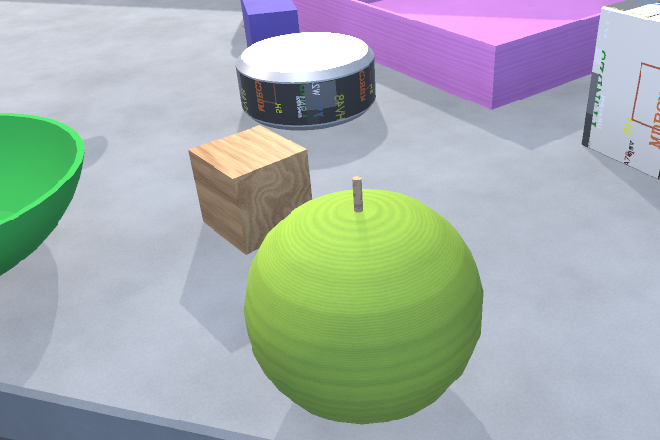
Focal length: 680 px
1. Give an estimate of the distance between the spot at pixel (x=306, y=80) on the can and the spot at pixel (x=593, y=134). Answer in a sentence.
A string stretched from the spot at pixel (x=306, y=80) on the can to the spot at pixel (x=593, y=134) would measure 15.9 cm.
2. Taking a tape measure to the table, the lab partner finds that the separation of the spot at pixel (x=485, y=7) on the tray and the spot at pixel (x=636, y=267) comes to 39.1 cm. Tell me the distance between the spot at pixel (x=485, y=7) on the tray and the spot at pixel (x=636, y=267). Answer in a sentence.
The spot at pixel (x=485, y=7) on the tray and the spot at pixel (x=636, y=267) are 39.1 cm apart.
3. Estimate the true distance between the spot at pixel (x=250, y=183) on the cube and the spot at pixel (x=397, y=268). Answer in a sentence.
Between the spot at pixel (x=250, y=183) on the cube and the spot at pixel (x=397, y=268), the distance is 12.2 cm.
